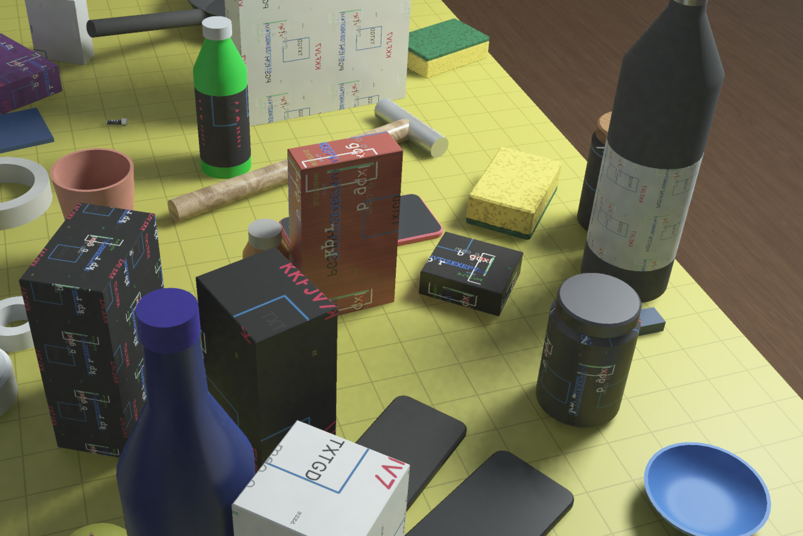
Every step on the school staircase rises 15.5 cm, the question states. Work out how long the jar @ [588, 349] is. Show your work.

Distance from the camera ~ 83.8 cm
Edges: (568, 424), (606, 275)
Size in the image = sqrt((606 - 568)**2 + (424 - 275)**2) = 154 px
Focal length ~ 1010 px
Real size = distance from the camera * size in the image / focal length = 83.8 * 154 / 1010 = 12.8 cm
